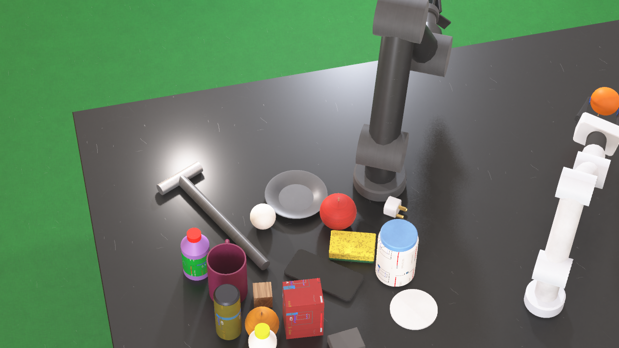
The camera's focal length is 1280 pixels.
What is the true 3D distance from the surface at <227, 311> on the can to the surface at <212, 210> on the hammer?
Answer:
Approx. 34cm.
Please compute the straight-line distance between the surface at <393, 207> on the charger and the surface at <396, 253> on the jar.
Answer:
Approx. 21cm.
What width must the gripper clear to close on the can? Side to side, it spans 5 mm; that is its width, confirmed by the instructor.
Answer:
Roughly 5cm. The 5 mm figure must have the wrong number or unit.
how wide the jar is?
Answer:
Approx. 8cm.
